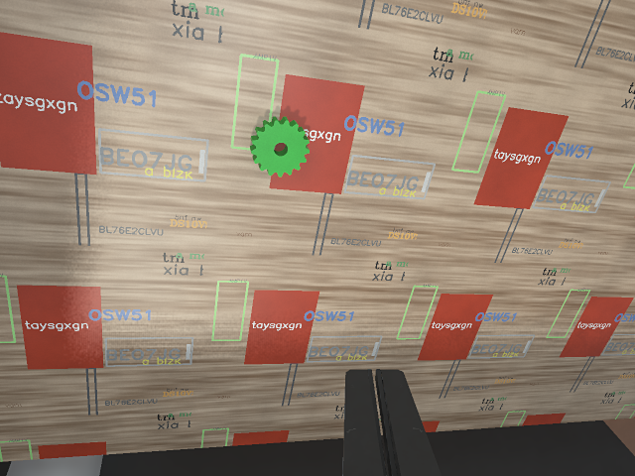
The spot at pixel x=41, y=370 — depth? Roughly 0.382 m.
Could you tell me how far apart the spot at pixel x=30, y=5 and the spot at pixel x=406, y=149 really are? Roughly 0.25 m.
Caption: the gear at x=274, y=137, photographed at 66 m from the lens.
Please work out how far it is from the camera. 66 m can't be right. It looks like about 0.32 m.
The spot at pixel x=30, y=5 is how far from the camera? Roughly 0.263 m.
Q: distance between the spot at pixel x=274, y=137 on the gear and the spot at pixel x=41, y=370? Roughly 0.265 m.
